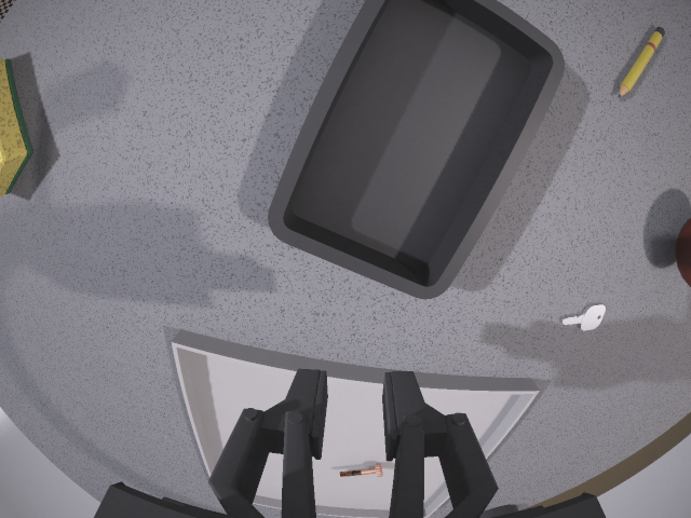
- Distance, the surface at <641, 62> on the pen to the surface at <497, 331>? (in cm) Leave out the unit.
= 21.3
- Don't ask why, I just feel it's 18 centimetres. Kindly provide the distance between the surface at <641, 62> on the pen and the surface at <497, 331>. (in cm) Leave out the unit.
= 21.3
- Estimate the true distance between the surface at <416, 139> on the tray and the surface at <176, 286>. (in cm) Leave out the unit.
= 17
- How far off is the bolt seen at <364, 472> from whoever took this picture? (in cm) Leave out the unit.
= 24.9
